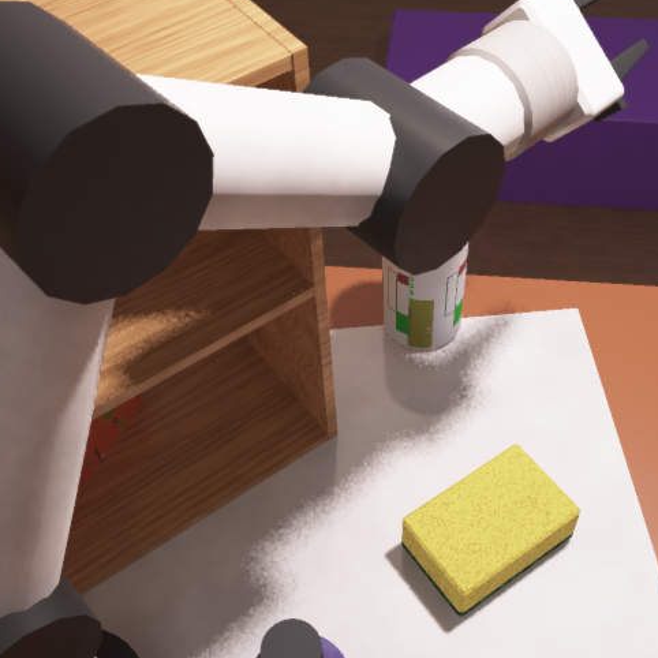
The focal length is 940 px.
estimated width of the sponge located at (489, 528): 7.4 cm
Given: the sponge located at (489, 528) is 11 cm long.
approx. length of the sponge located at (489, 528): 11 cm
